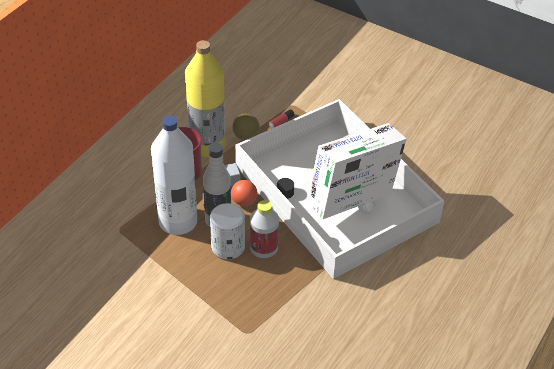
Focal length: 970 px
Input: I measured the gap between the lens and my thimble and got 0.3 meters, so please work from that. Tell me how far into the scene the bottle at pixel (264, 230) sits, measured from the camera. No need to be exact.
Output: 2.1 meters
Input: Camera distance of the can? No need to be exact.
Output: 2 meters
